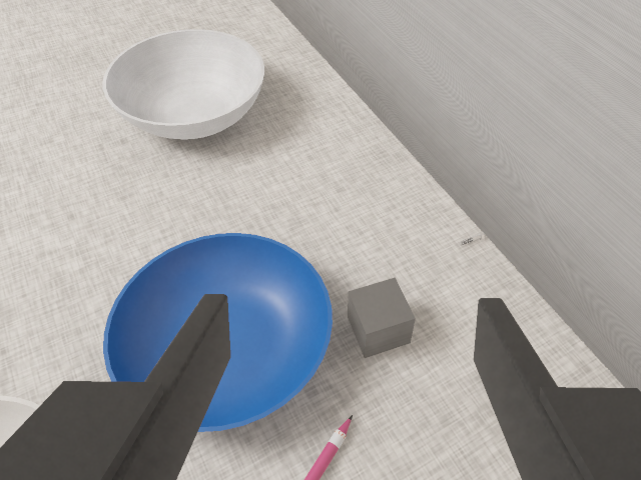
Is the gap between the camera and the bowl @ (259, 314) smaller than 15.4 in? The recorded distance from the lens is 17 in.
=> nope
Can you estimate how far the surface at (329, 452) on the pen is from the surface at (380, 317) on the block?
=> approximately 3.7 in
